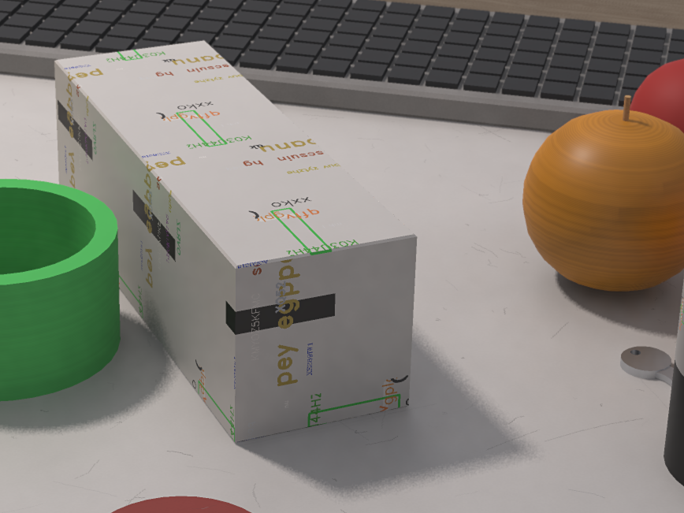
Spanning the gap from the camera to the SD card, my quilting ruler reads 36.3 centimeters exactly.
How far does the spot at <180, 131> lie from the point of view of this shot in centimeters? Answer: 77.6 centimeters
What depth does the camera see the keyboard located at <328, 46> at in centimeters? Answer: 101.7 centimeters
